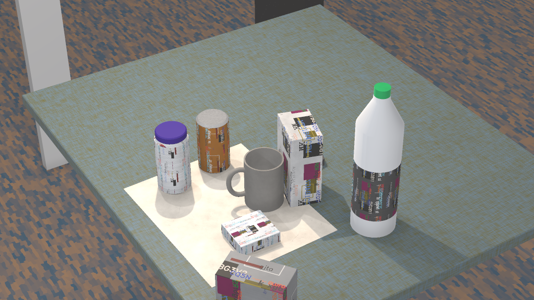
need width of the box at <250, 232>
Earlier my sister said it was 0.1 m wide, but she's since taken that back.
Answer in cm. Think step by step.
Depth ≈ 189.8 cm
Edge pixels: (228, 241), (272, 224)
Span in the image = sqrt((272 - 228)^2 + (241 - 224)^2) = 47 px
Focal length ≈ 1010 px
Real span = depth * span in the image / focal length = 189.8 * 47 / 1010 = 8.8 cm
